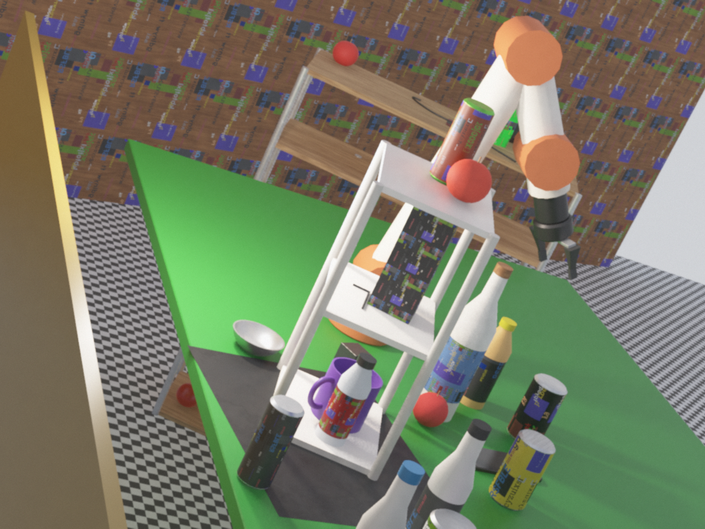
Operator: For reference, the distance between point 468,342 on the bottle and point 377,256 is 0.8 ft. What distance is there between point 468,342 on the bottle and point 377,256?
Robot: 0.8 ft.
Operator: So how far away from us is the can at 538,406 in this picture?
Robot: About 6.8 ft.
